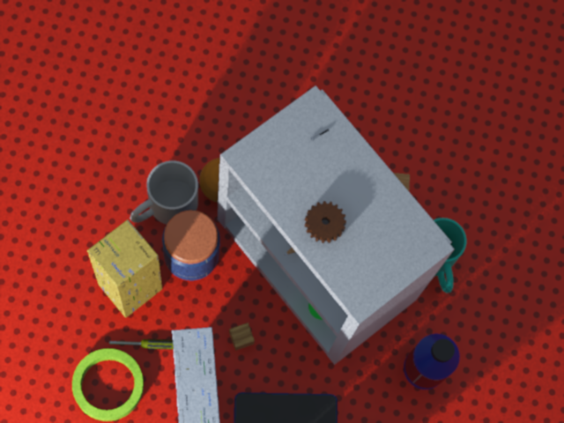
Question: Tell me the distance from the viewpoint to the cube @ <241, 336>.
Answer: 179 cm.

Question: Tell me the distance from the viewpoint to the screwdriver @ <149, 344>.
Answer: Roughly 180 cm from the viewpoint.

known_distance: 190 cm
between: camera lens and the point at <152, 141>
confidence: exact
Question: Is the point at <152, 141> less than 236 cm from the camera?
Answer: Yes.

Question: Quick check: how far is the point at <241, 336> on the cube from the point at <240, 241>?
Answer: Straight line: 14 cm.

